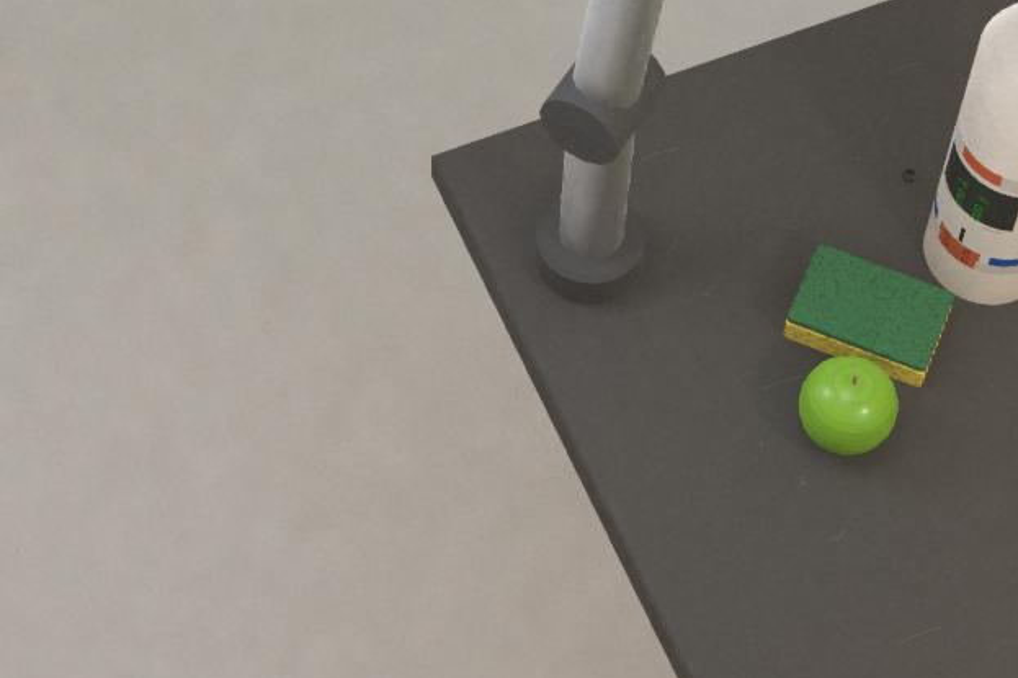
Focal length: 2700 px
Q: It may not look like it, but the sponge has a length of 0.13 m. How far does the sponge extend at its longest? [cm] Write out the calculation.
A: True span = 13.0 cm (your figure)
There's nothing to calculate: the length is 13.0 cm.
